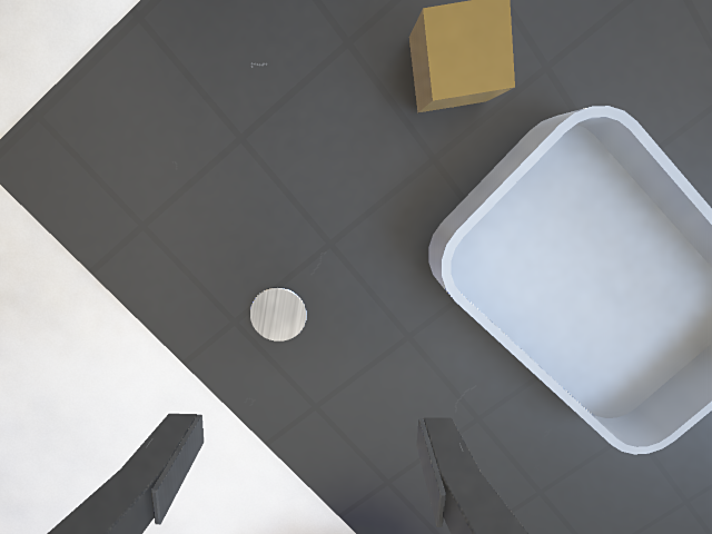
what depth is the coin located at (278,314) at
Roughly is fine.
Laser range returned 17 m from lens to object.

About 17 cm, going by the photo. Is 17 m a typo?

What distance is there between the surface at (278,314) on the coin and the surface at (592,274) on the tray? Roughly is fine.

Around 13 cm

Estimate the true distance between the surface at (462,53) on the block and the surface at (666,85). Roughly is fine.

Around 9 cm

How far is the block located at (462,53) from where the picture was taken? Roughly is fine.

Around 13 cm

